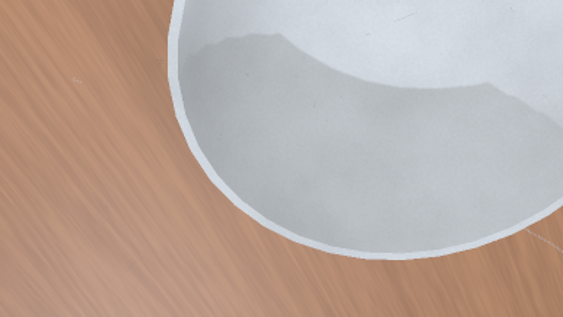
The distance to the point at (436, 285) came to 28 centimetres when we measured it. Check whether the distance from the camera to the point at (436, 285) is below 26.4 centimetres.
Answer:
No
